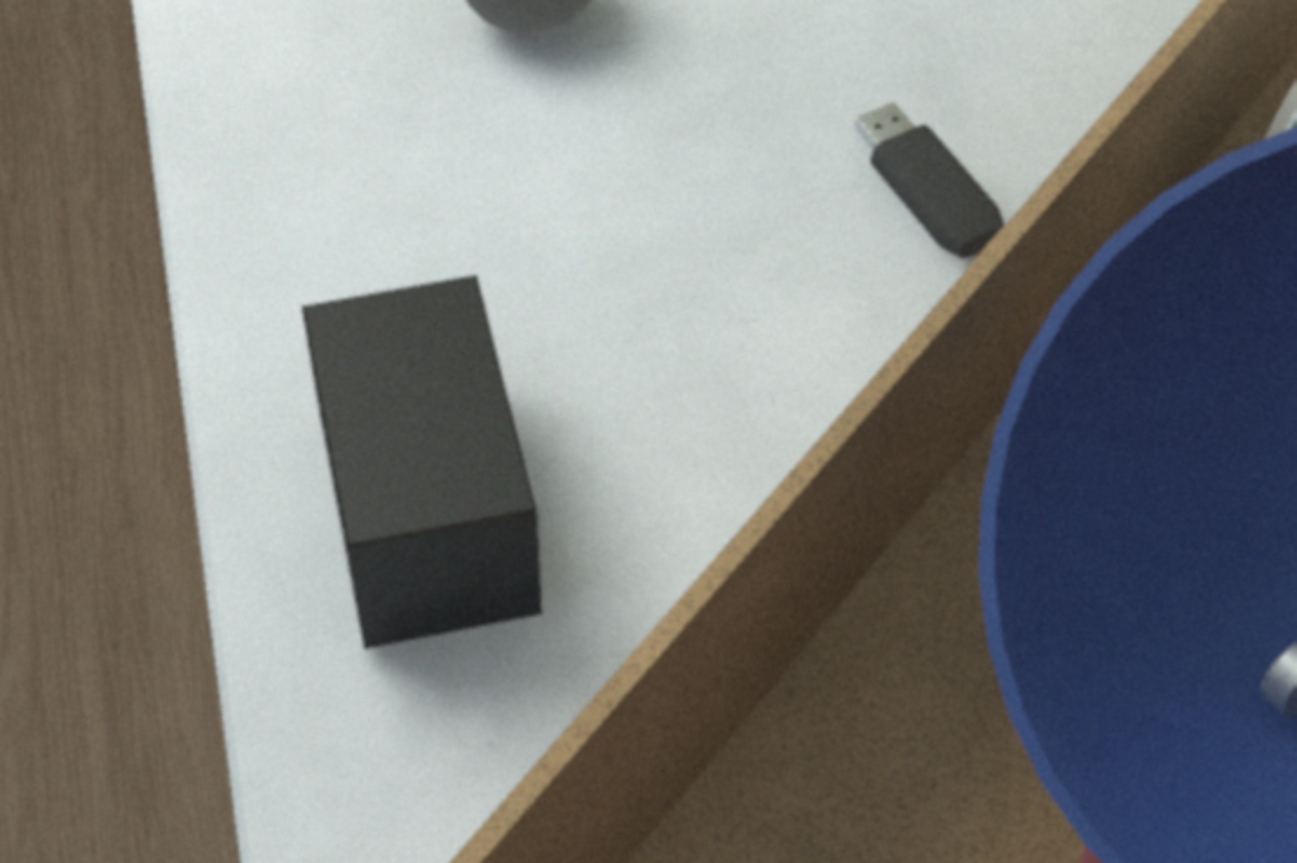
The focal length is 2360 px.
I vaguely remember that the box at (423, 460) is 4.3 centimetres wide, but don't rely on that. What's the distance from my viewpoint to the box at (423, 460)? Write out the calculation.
Real size ≈ 4.1 cm
Edges: (331, 477), (520, 442)
Size in the image = √((520 - 331)² + (477 - 442)²) = 192 px
Distance = focal length · real size / size in the image = 2360 · 4.1 / 192 = 50.4 cm
